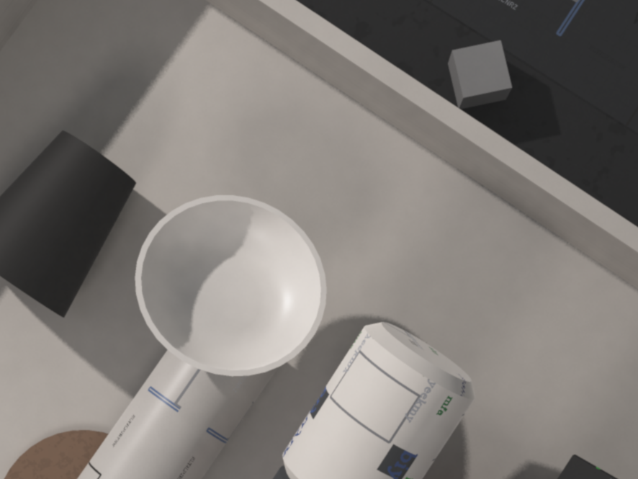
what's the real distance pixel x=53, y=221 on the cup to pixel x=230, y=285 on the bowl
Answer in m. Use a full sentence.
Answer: The 3D distance between pixel x=53, y=221 on the cup and pixel x=230, y=285 on the bowl comes to 0.096 metres.
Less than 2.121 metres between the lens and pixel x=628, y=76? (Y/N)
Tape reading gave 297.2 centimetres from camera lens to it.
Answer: N
